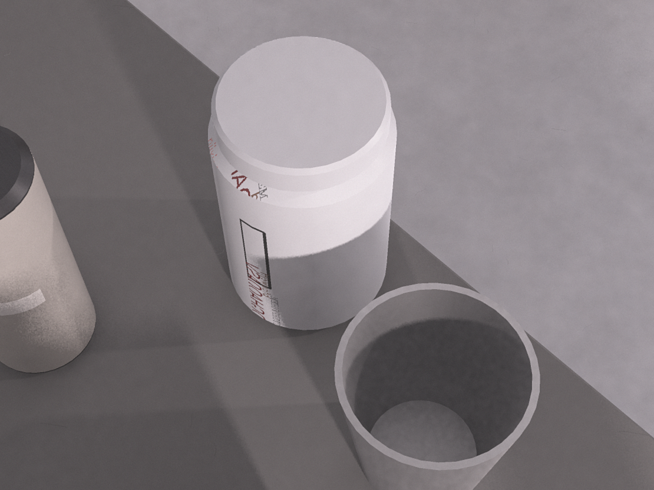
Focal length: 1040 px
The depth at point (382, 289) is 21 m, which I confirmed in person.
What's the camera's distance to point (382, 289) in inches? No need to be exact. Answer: I think there's been a mix-up: it looks like 21 in, not 21 m.
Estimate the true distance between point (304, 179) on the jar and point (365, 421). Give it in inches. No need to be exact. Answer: Just about 5 in.
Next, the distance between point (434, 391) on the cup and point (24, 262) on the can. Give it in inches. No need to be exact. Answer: Approximately 8 in.
